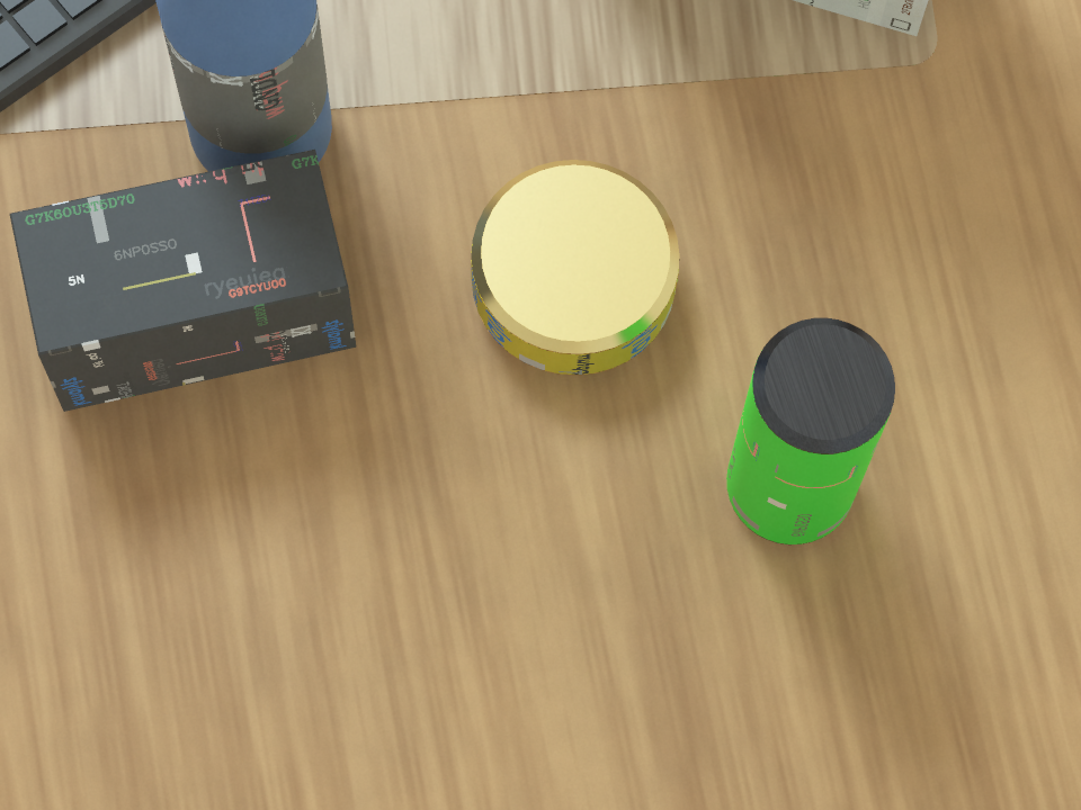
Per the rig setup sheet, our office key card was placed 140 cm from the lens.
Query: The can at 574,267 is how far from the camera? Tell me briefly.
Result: 118.7 cm, roughly.
